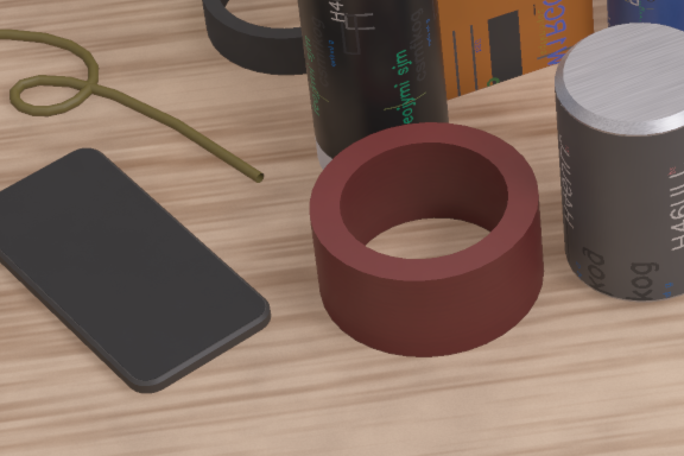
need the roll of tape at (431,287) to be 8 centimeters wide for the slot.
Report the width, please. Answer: 10 centimeters
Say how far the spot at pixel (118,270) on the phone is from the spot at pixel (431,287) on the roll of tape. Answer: 16 centimeters
